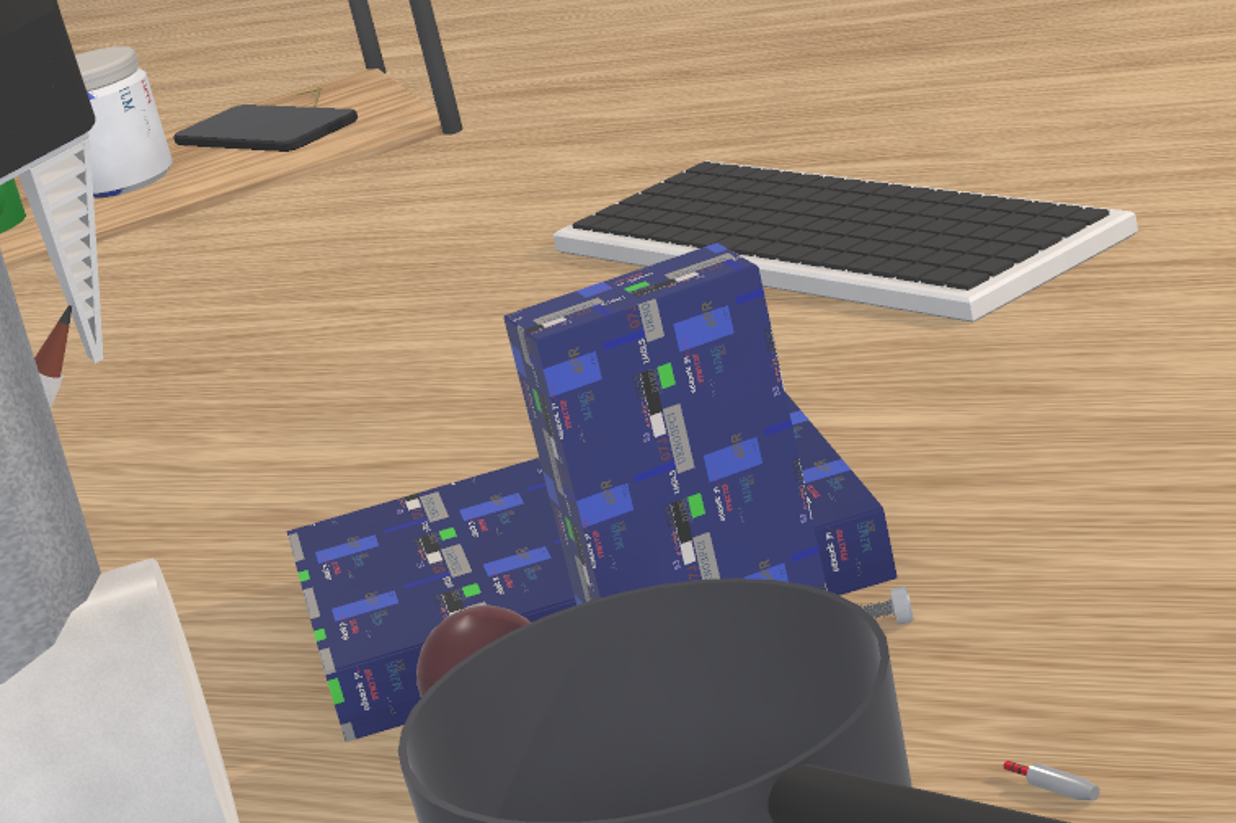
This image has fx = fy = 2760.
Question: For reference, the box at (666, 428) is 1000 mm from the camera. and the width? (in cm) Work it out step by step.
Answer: Distance from the camera ≈ 100.0 cm (as stated)
Edges: (543, 465), (789, 413)
Size in the image = √((789 - 543)² + (465 - 413)²) = 251 px
Physical size = distance from the camera · size in the image / focal length = 100.0 · 251 / 2760 = 9.1 cm
